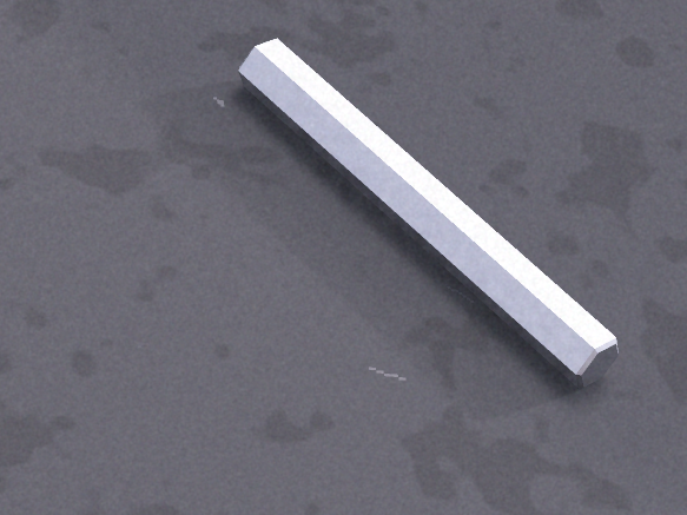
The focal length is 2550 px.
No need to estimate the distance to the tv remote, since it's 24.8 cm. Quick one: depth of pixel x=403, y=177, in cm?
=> 29.4
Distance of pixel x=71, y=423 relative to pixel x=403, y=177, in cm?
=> 5.4
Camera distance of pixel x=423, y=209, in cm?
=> 29.2
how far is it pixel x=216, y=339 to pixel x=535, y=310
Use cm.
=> 3.6
